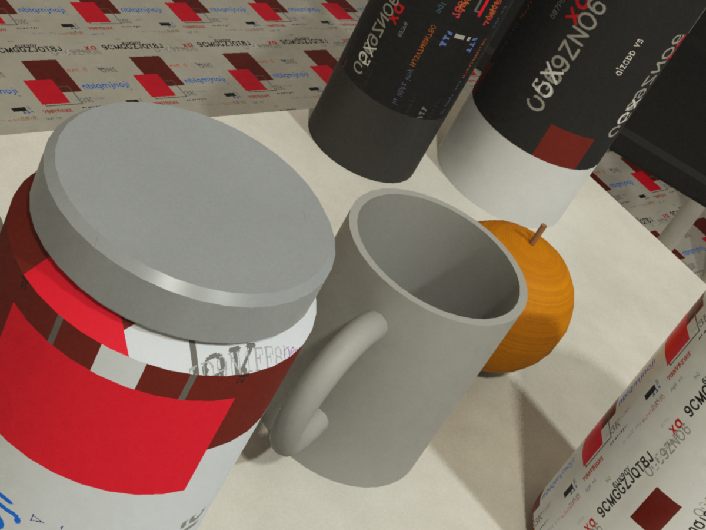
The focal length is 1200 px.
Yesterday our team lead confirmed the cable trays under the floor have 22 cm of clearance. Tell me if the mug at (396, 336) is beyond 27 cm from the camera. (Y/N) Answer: Y
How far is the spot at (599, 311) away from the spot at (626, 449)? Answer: Roughly 19.3 cm
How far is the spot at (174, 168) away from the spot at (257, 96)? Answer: Roughly 167.6 cm
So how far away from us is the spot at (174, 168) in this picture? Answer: Roughly 27.5 cm
